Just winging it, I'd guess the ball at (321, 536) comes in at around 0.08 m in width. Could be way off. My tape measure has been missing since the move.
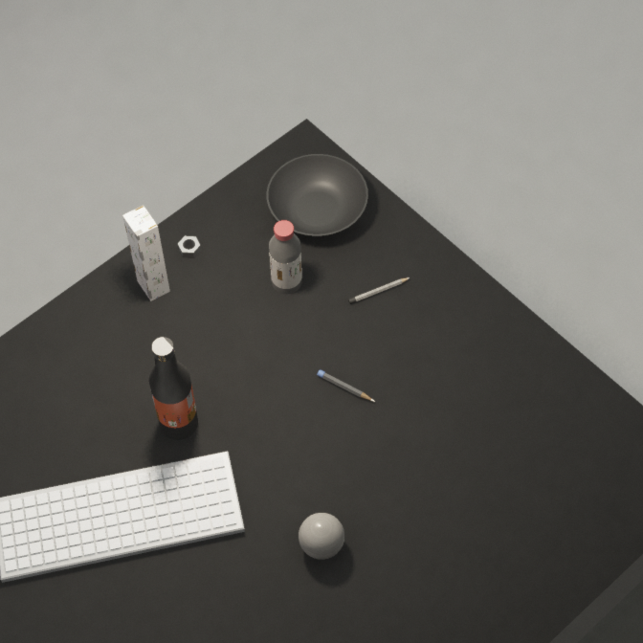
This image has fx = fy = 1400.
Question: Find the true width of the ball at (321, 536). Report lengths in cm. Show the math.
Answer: Depth ≈ 200.4 cm
Opposite edges: (299, 536), (343, 536)
Size in pixels = 343 - 299 = 44 px
Physical size = depth * size in pixels / focal length = 200.4 * 44 / 1400 = 6.3 cm
